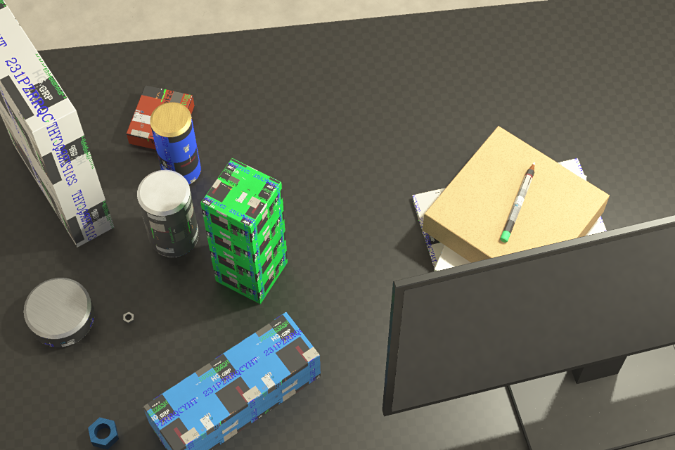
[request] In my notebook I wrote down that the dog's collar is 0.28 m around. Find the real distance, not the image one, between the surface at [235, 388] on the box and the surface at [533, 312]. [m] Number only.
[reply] 0.4
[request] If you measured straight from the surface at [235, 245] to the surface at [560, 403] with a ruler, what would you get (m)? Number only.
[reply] 0.45
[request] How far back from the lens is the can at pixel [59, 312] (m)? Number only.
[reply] 1.63
